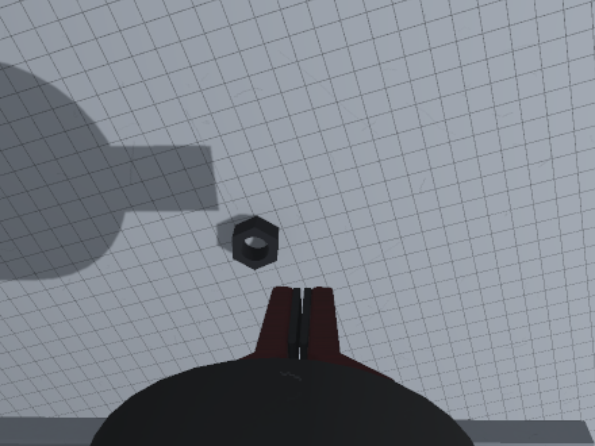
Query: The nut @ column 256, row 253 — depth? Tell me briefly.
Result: 219 millimetres.
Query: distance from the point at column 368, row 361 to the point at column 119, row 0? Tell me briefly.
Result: Around 166 millimetres, point to point.
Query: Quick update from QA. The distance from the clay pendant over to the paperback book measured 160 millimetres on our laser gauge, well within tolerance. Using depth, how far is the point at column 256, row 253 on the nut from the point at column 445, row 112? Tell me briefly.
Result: They're about 84 millimetres apart.
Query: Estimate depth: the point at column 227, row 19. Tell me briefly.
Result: About 179 millimetres from the camera.
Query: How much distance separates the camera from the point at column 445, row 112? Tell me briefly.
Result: 191 millimetres, roughly.
